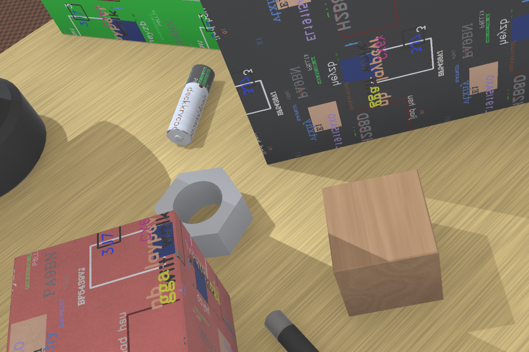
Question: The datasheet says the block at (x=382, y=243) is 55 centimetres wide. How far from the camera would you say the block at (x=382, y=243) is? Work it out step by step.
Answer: 55 centimetres can't be right, so I'll go by the picture.
Real size ≈ 4.1 cm
Endpoints: (331, 254), (433, 233)
Apparent size = √((433 − 331)² + (254 − 233)²) = 104 px
Focal length ≈ 660 px
Distance from the camera = focal length × real size / apparent size = 660 × 4.1 / 104 = 26.0 cm
